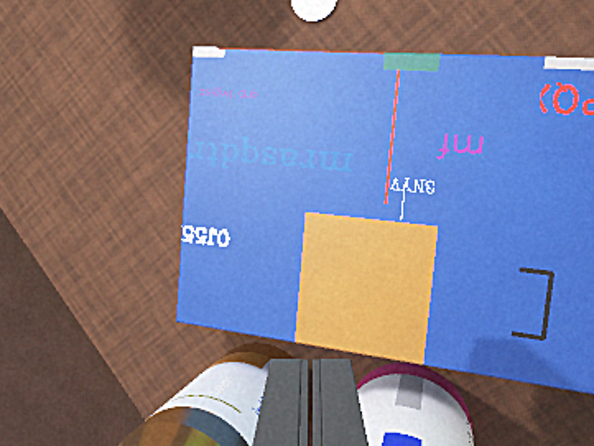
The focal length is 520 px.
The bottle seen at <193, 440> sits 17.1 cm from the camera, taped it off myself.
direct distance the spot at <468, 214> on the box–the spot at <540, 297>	3.7 cm
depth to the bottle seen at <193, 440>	17.1 cm
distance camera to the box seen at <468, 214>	17.9 cm
